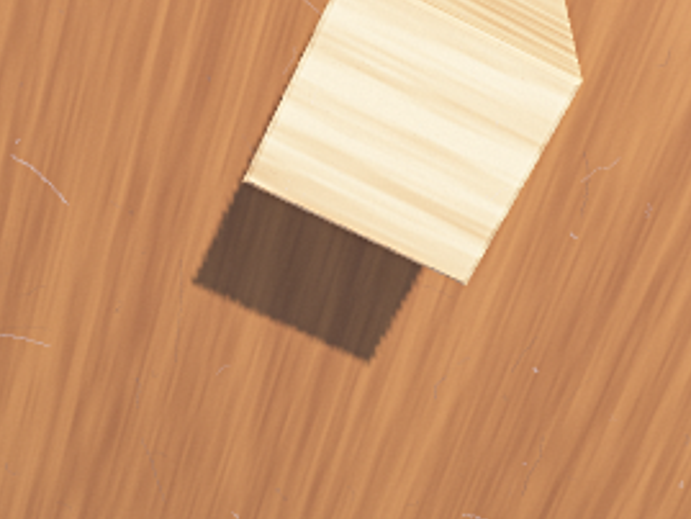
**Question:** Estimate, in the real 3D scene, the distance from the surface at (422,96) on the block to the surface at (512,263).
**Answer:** Estimated: 11.1 cm.

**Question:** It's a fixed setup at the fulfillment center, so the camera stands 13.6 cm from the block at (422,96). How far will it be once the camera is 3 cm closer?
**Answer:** Going by the figure you gave, it's 10.6 cm.

